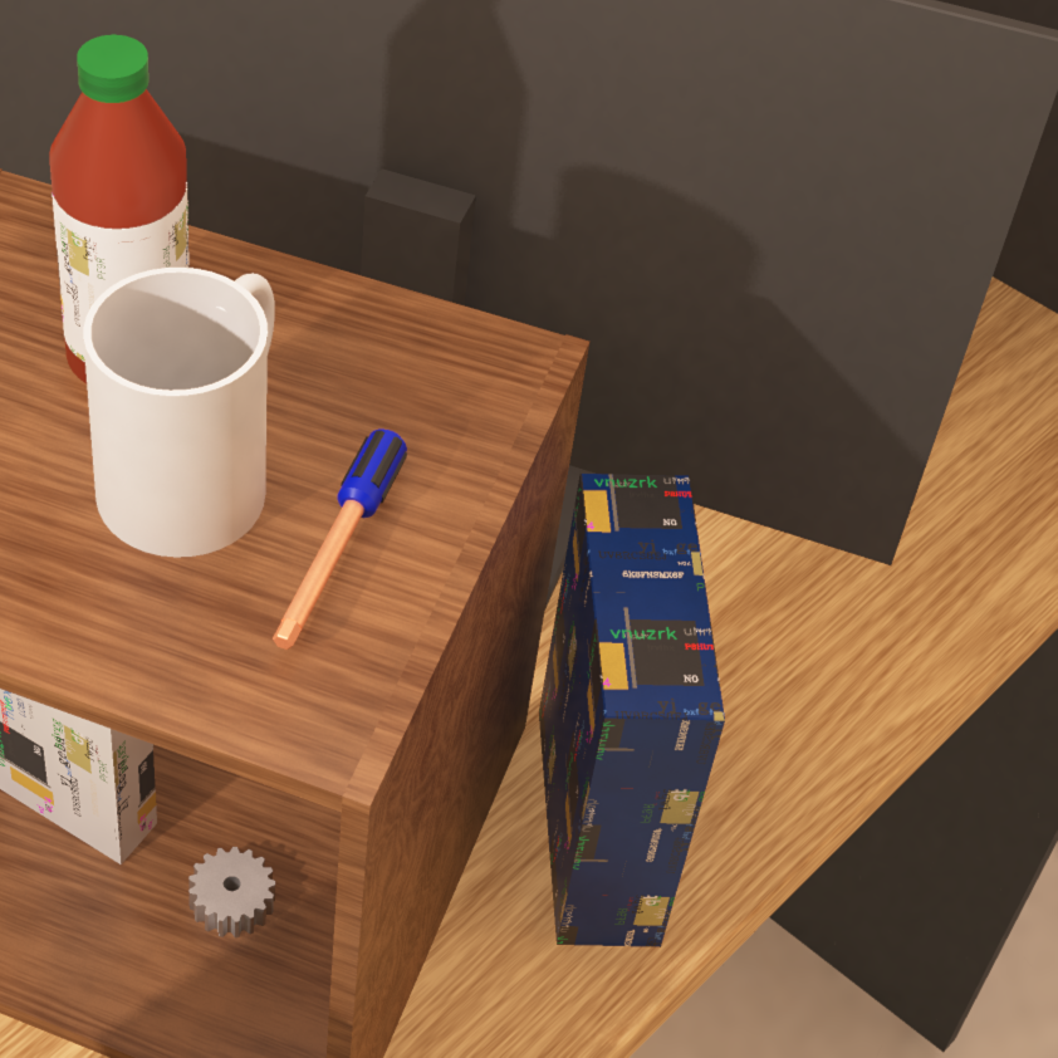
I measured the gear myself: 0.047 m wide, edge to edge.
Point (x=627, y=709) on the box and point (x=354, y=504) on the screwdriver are 0.184 m apart.
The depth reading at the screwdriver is 0.981 m.
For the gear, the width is 0.047 m.
